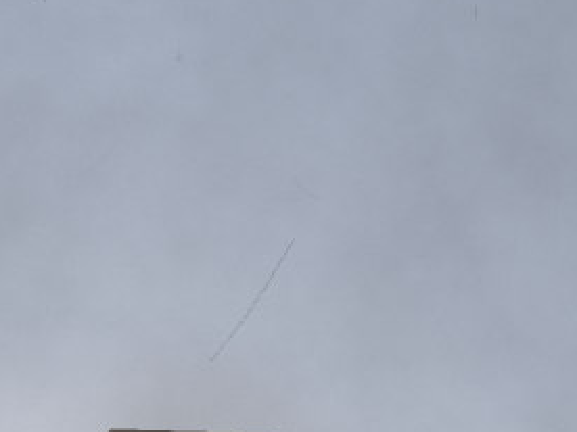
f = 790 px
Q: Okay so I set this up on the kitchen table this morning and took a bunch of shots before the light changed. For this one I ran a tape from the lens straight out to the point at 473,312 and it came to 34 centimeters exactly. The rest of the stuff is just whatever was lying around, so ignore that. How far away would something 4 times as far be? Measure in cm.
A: That would be 136 cm.
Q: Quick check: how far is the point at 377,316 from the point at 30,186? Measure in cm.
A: I get 15.4 cm.
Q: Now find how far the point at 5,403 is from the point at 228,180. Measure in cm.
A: I get 13 cm.
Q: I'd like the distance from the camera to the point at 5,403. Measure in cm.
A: 31.2 cm.
